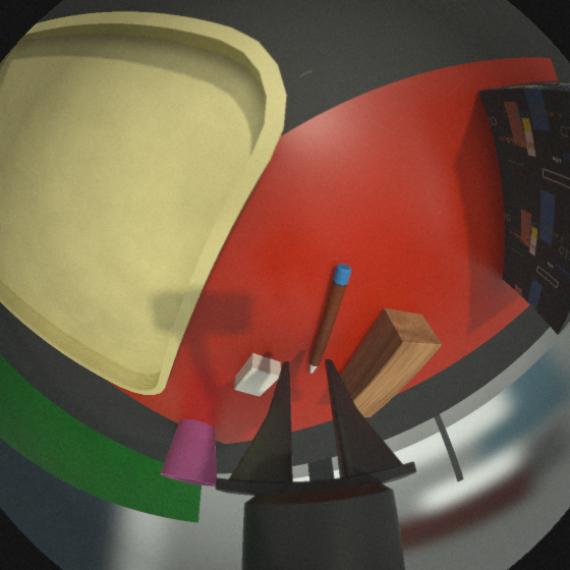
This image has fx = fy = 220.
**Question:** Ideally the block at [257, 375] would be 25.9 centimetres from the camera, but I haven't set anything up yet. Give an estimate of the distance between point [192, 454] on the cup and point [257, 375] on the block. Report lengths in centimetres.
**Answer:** 17.4

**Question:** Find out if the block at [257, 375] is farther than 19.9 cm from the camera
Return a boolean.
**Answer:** False

